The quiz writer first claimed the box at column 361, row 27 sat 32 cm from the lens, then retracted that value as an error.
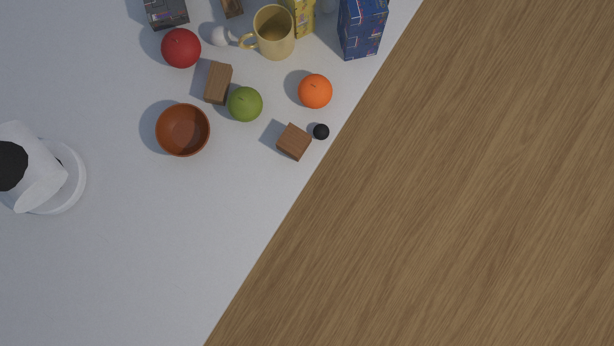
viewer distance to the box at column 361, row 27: 119 cm
